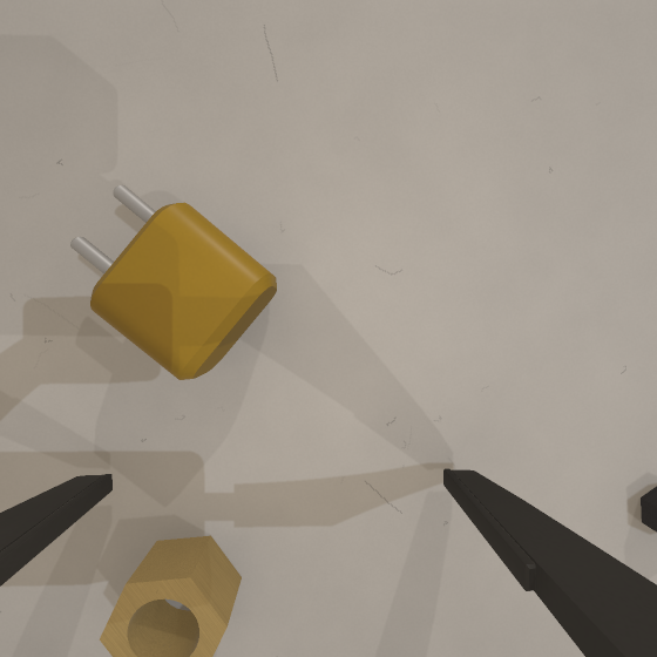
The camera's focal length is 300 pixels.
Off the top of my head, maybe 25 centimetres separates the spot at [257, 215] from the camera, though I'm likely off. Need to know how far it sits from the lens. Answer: Approx. 10 centimetres.
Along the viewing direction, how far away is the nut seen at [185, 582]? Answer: Approx. 8.8 centimetres.
